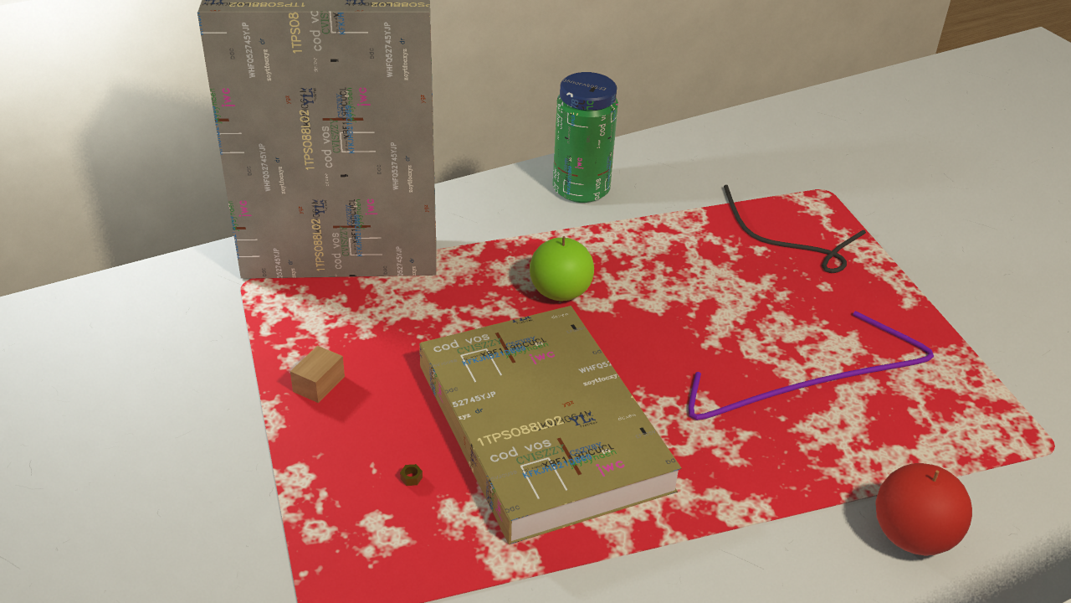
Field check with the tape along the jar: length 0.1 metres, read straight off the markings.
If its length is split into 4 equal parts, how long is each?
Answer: 0.025 metres
